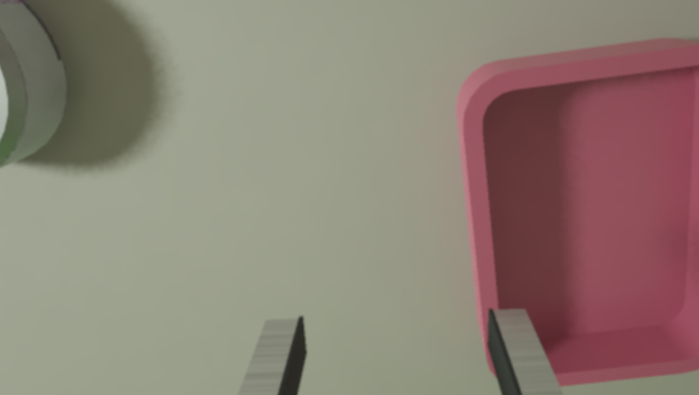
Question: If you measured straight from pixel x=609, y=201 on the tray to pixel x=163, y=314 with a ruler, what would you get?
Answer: ~231 millimeters.

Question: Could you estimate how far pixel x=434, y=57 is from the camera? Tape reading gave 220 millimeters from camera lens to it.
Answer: 220 millimeters.

